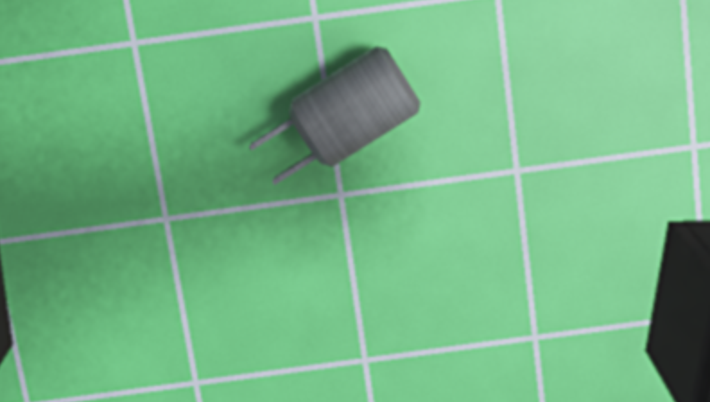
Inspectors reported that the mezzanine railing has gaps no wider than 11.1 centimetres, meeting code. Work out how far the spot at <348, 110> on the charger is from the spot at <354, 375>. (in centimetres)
Approx. 9.8 centimetres.
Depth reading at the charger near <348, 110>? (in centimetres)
Approx. 23.4 centimetres.
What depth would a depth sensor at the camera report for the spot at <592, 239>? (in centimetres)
Approx. 27.1 centimetres.
